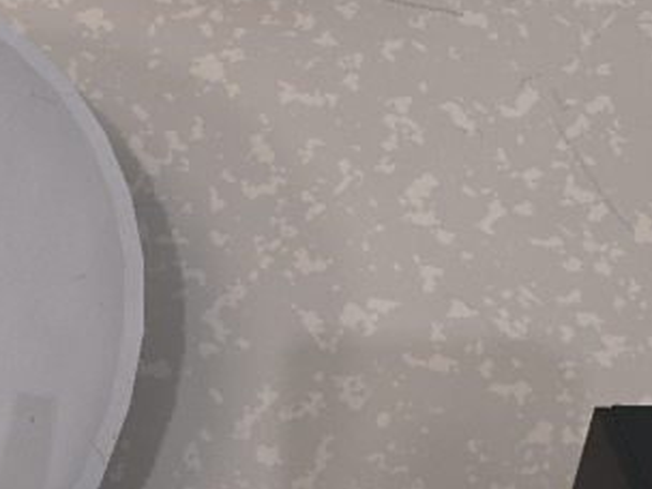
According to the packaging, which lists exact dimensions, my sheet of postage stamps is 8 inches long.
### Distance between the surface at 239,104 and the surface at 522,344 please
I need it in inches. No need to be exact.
3 inches

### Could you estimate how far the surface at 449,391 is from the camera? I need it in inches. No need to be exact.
8 inches

